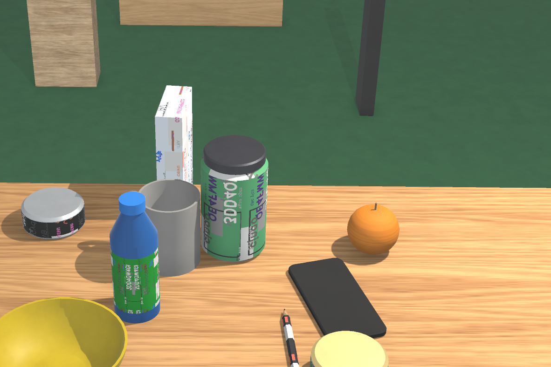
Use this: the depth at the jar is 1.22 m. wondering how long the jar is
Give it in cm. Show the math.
Distance = 122.0 cm, as given
Endpoints: (234, 135), (234, 261)
Size in pixels = 261 - 135 = 126 px
Focal length: about 950 px
True size = distance * size in pixels / focal length = 122.0 * 126 / 950 = 16.2 cm
